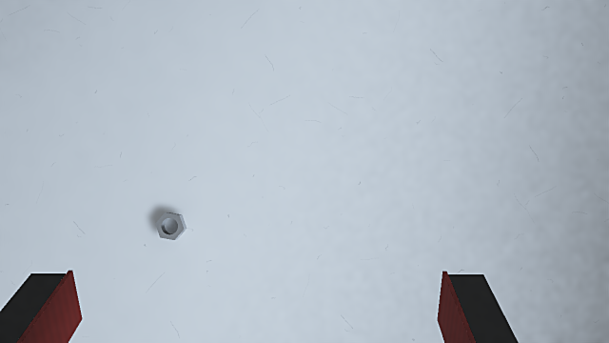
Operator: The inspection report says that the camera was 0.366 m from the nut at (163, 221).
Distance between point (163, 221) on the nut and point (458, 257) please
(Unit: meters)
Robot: The distance from point (163, 221) on the nut to point (458, 257) is 0.2 m.
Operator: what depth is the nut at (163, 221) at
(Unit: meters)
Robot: In camera coordinates, the nut at (163, 221) has a depth of 0.366 m.
